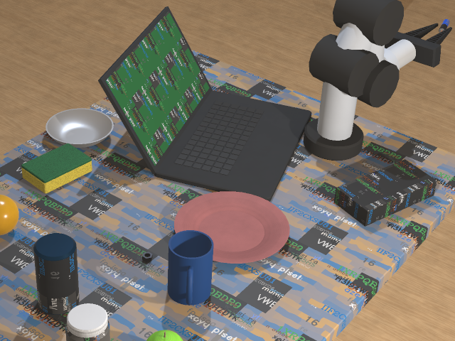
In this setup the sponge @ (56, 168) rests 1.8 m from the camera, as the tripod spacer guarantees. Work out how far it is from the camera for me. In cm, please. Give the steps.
Depth ~ 180.0 cm, as given
So the depth is 180.0 cm.
